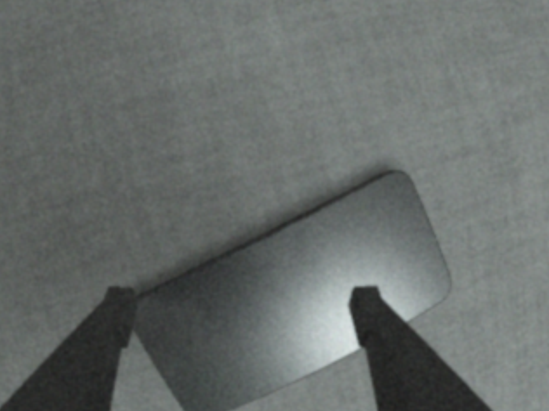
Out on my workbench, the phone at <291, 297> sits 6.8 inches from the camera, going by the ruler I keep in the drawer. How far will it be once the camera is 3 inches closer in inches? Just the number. 3.8
